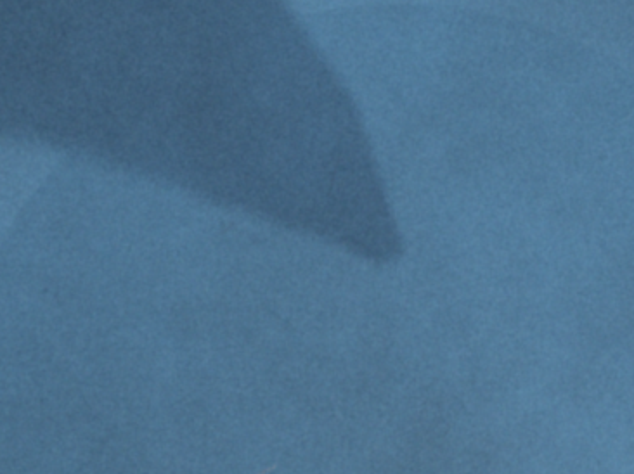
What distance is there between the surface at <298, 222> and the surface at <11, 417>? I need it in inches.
About 2 inches, straight-line.

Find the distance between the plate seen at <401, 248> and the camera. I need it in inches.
Its depth is about 5.8 inches.

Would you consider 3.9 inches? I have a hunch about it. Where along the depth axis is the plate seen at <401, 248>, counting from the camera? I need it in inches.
5.8 inches from the camera.

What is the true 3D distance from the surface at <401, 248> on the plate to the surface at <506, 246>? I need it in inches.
I get 0.7 inches.

